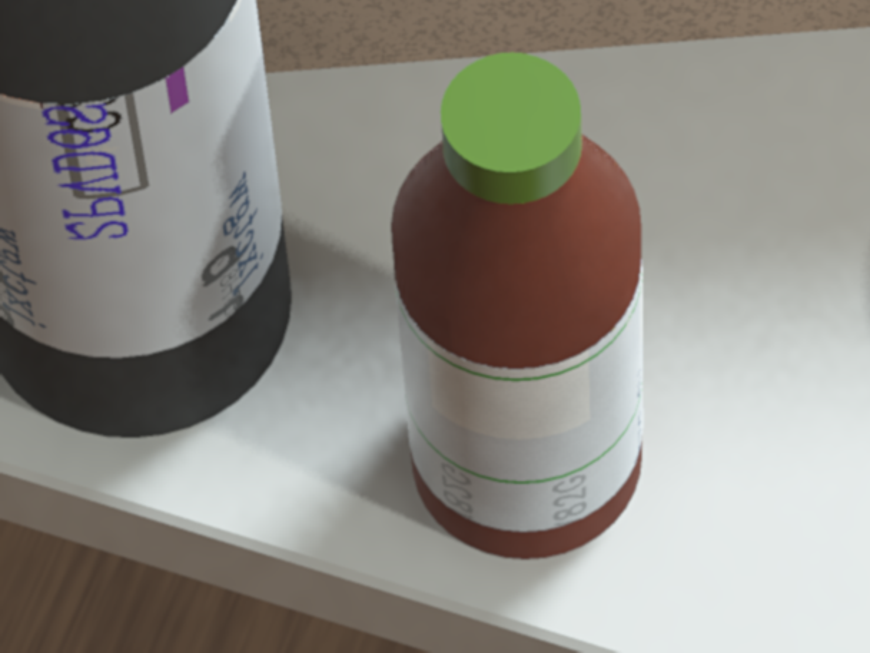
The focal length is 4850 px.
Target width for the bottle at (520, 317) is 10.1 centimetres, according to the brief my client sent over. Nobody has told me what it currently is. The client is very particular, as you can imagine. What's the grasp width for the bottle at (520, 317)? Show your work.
Distance from the camera ≈ 108.1 cm
Edge pixels: (397, 306), (641, 306)
Size in pixels = 641 - 397 = 244 px
Physical size = distance from the camera * size in pixels / focal length = 108.1 * 244 / 4850 = 5.4 cm
